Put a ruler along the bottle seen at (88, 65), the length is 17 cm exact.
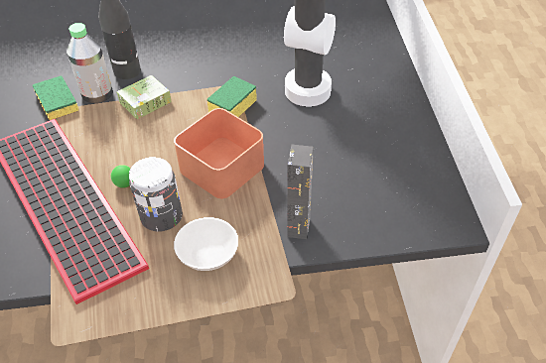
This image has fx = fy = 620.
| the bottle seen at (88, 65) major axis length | 17 cm |
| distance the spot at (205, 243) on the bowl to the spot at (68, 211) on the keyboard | 27 cm |
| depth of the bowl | 112 cm |
